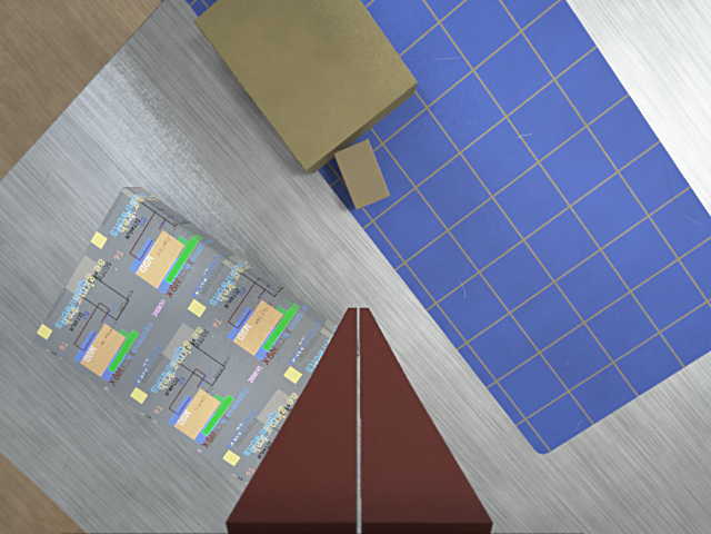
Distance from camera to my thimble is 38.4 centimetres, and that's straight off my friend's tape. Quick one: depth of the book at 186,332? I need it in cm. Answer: 35.4
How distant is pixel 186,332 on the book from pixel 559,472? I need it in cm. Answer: 35.9
